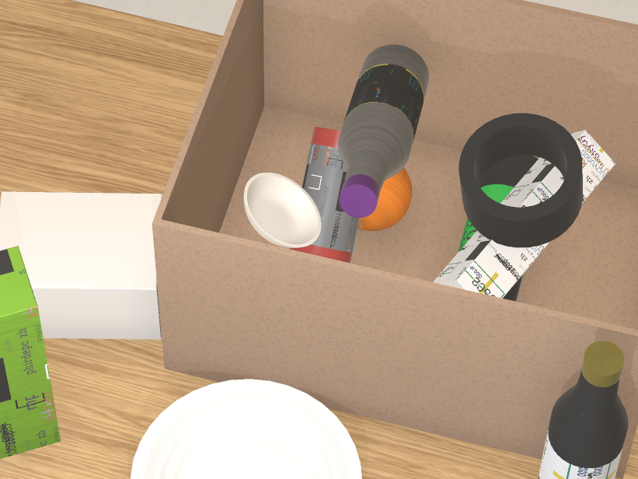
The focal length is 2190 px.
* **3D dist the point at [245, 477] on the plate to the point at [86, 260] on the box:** 0.23 meters
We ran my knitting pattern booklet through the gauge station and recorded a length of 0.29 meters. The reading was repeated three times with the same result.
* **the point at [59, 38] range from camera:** 2.09 meters
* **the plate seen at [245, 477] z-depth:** 1.82 meters
